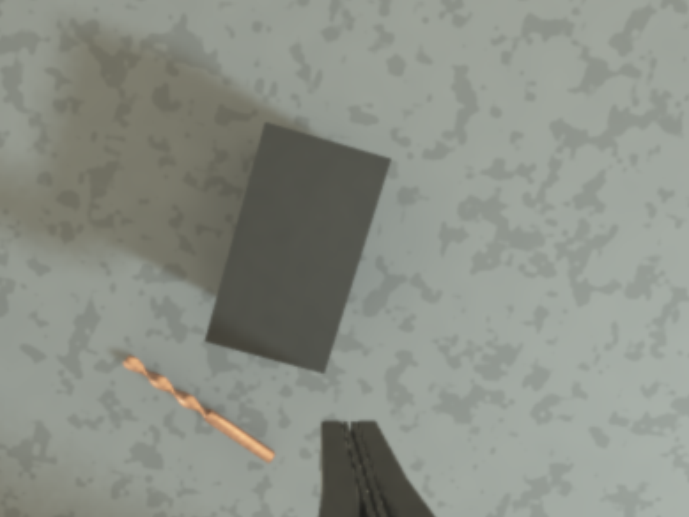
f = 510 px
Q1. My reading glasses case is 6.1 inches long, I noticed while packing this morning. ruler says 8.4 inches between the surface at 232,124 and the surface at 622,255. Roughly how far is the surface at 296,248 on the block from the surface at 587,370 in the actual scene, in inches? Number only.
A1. 7.4

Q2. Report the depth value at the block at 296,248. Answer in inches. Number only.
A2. 7.8

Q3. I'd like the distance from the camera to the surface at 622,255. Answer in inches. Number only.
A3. 11.4

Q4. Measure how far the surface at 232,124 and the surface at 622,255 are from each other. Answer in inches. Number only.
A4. 8.4

